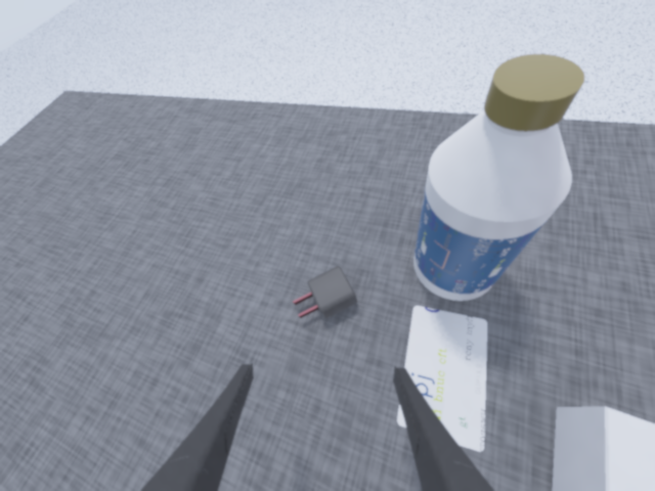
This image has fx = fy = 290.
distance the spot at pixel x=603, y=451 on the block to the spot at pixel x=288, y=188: 305 mm
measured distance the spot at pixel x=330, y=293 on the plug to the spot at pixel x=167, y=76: 2410 mm
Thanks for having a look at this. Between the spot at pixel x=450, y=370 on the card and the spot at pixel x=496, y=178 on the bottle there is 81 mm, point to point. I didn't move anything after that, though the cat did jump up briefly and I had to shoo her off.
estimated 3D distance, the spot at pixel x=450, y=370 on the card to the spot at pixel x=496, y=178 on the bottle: 81 mm
